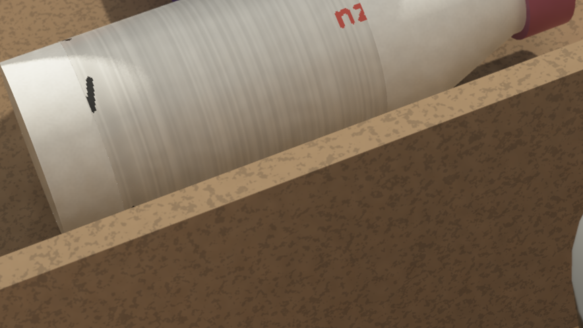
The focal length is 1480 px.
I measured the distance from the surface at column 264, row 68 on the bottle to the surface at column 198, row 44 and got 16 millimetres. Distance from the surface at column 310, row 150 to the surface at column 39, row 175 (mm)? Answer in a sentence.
The segment joining the surface at column 39, row 175 and the surface at column 310, row 150 has a length of 111 millimetres.
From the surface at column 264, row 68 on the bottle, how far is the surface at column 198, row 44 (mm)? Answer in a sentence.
A string stretched from the surface at column 264, row 68 on the bottle to the surface at column 198, row 44 would measure 16 millimetres.
